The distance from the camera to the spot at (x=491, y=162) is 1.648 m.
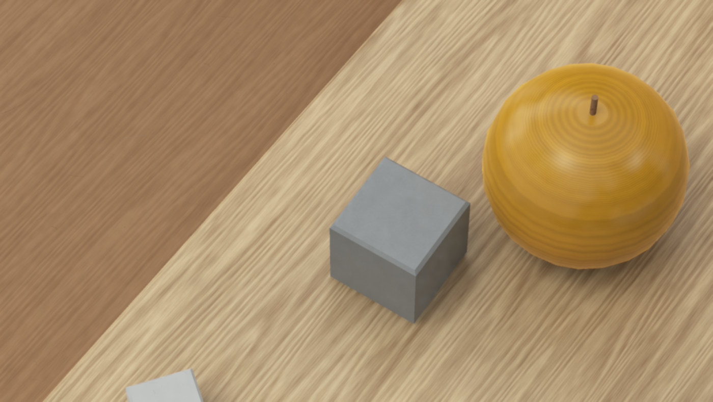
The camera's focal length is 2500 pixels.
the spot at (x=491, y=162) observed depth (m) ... 1.648
